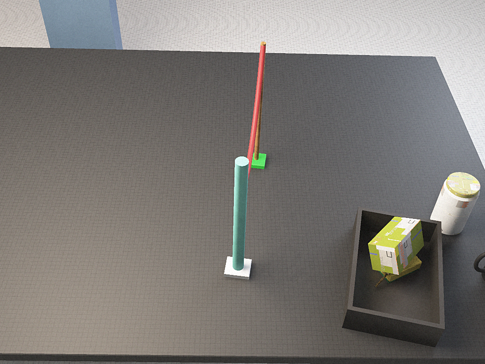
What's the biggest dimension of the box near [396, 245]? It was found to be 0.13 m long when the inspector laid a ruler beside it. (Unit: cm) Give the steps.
True size ≈ 13.0 cm (as stated)
Answer: 13.0 cm
